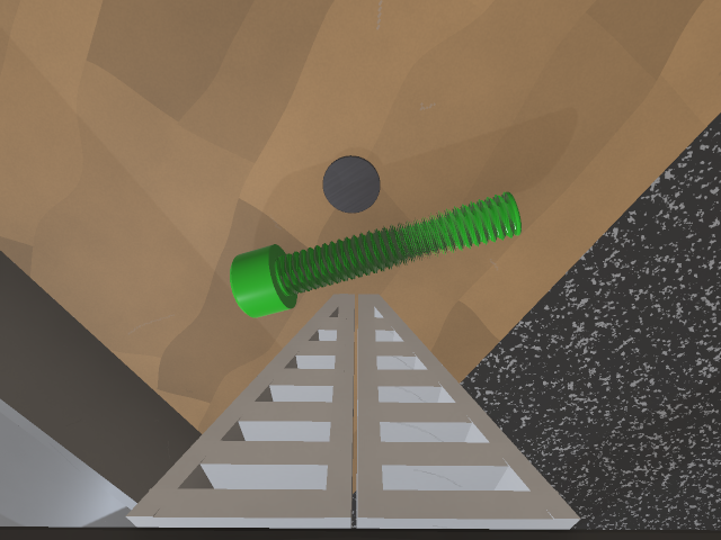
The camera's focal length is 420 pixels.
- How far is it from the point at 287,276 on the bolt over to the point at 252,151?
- 46mm
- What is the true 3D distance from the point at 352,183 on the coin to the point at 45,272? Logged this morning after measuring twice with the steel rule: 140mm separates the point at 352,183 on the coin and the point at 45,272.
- 140mm
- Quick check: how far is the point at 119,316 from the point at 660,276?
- 235mm
